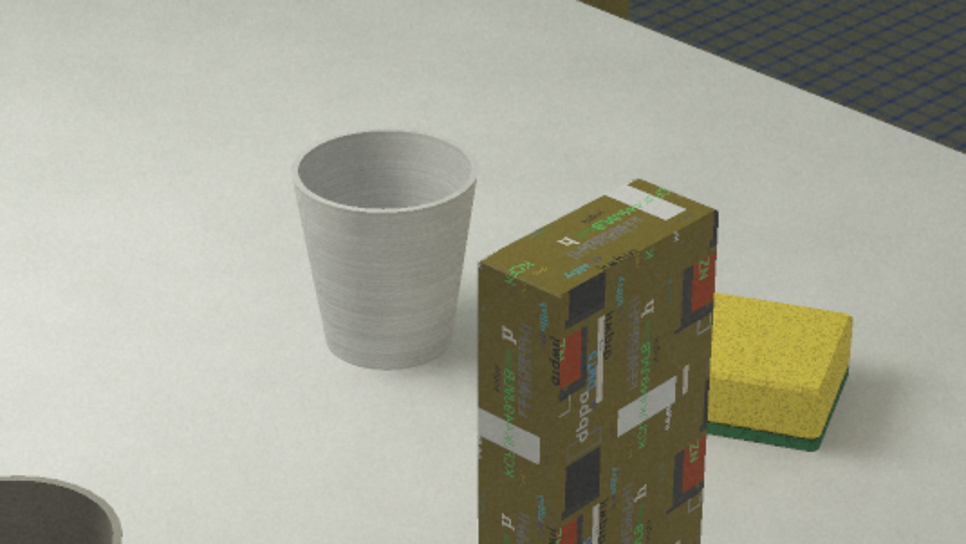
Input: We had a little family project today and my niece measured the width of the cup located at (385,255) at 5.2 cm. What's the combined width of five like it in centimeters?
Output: 26 cm
